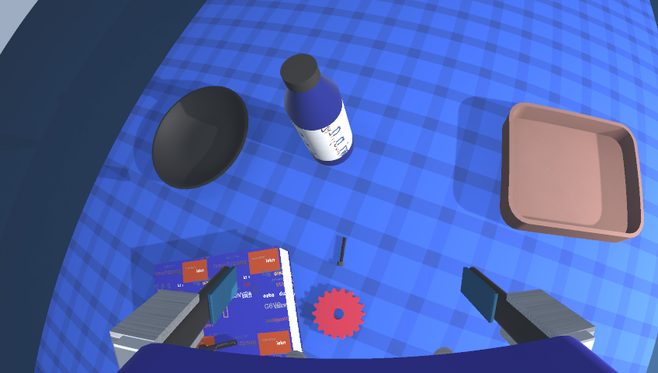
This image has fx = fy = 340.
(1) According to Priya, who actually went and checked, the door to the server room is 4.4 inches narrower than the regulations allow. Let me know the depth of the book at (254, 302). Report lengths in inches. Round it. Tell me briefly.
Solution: The camera is 12 inches from the book at (254, 302).
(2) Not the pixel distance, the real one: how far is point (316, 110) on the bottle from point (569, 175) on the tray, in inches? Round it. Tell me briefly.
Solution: I'd say 11 inches.
